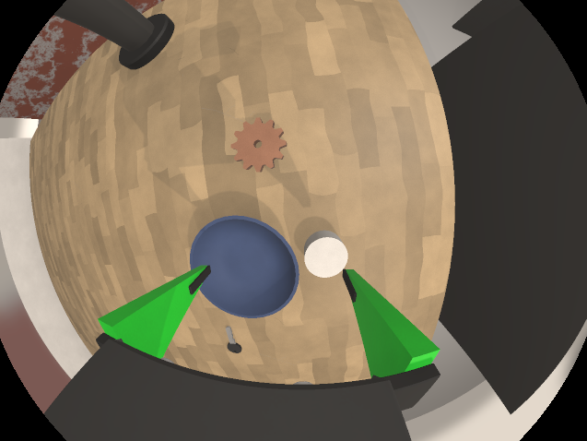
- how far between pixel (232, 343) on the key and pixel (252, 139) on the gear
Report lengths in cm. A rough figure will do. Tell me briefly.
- Looks like 24 cm.
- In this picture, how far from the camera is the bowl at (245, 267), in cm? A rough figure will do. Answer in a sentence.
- That's 19 cm.
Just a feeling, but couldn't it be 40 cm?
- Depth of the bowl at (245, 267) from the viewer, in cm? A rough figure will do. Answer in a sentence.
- It's 19 cm away.
